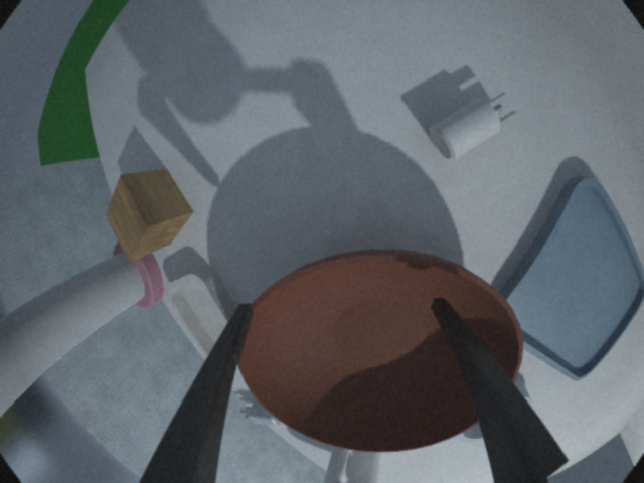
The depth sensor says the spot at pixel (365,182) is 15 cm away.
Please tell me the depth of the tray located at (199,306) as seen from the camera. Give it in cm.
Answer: ~22 cm.
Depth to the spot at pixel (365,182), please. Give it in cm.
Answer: 15 cm.
